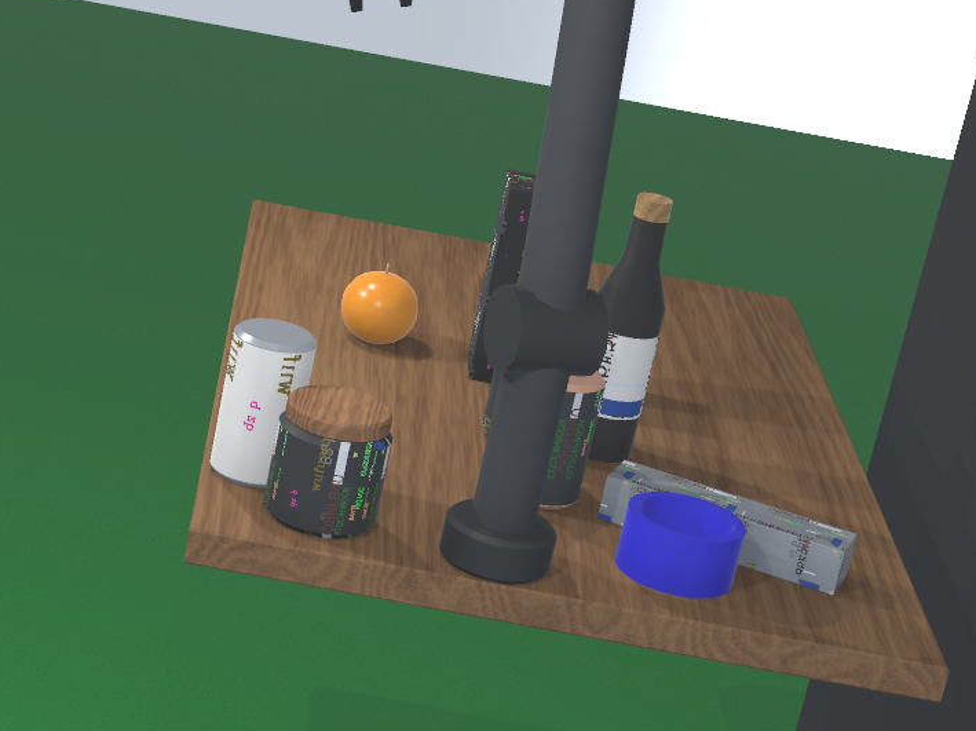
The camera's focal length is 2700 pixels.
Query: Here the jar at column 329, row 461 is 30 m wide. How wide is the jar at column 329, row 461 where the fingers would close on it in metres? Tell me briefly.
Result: I think there's been a mix-up: it looks like 0.1 m, not 30 m.
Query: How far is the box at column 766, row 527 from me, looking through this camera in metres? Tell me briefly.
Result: Around 2.1 m.
